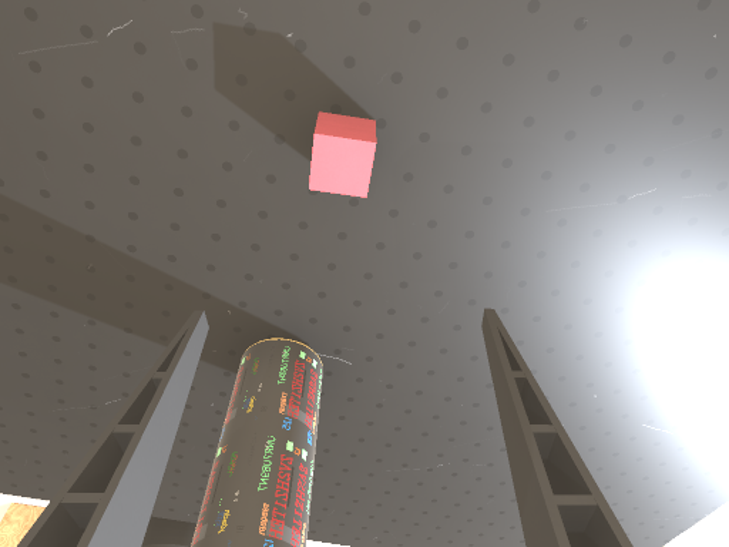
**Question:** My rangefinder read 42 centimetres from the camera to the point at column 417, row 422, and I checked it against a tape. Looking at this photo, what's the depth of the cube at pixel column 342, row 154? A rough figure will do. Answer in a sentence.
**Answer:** Along the camera's viewing axis, the cube at pixel column 342, row 154 is 24 centimetres out.

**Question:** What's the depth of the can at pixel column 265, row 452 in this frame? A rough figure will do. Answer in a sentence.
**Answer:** The range from the camera to the can at pixel column 265, row 452 is 28 centimetres.

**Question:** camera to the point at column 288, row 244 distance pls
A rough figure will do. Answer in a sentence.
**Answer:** Seen from the camera, the point at column 288, row 244 lies at a depth of 31 centimetres.

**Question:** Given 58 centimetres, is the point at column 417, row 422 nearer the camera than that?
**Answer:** yes

